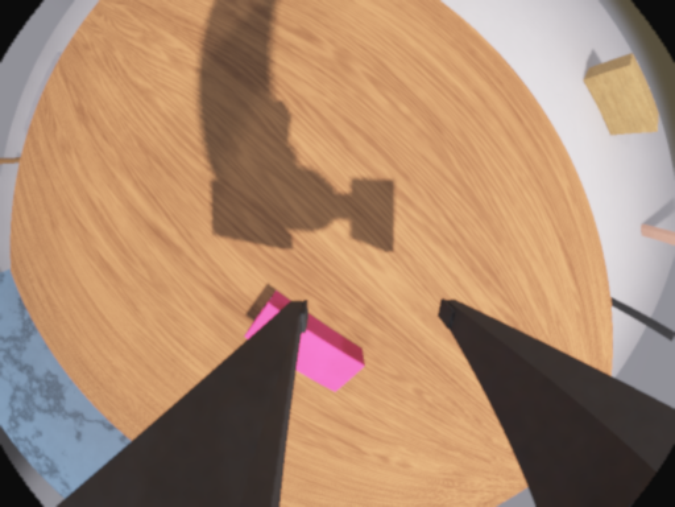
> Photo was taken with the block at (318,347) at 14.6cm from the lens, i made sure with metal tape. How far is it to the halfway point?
That would be 7.3cm.
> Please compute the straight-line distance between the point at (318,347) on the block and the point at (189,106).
19.3cm
